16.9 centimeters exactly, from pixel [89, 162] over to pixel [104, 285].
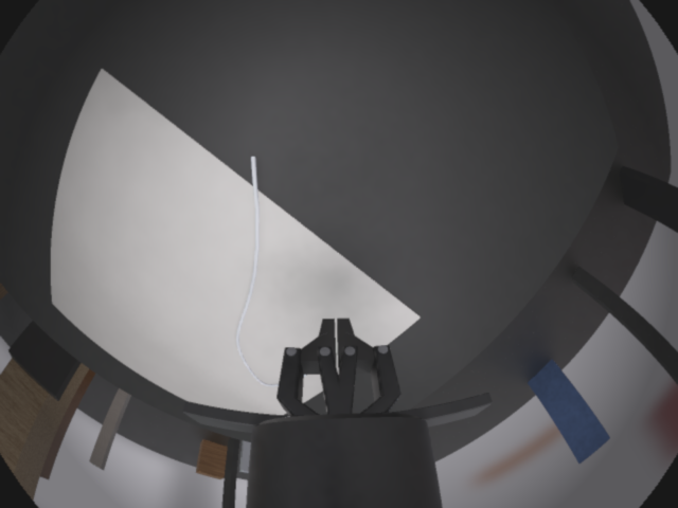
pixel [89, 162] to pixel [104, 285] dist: 16.9 centimeters
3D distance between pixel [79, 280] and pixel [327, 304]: 38.3 centimeters
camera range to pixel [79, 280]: 21.8 centimeters
